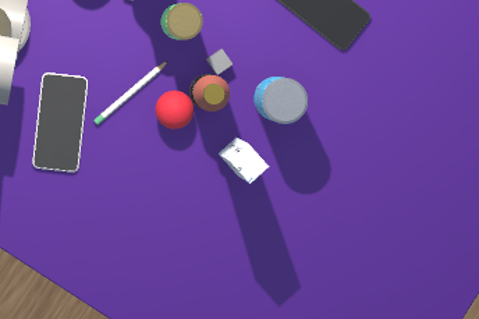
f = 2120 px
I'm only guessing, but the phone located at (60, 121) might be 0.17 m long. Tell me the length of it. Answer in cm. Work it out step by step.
Depth: about 316.0 cm
Edge pixels: (55, 168), (65, 76)
Apparent size = sqrt((65 - 55)^2 + (168 - 76)^2) = 93 px
Real size = depth * apparent size / focal length = 316.0 * 93 / 2120 = 13.9 cm
